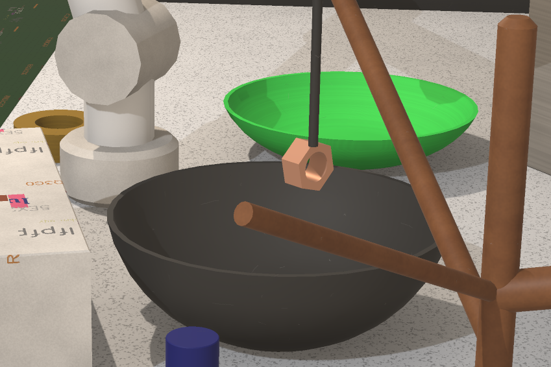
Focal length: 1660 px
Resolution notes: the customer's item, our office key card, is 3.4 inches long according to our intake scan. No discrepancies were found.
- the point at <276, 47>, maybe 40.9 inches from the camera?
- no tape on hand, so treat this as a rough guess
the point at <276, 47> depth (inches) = 54.6
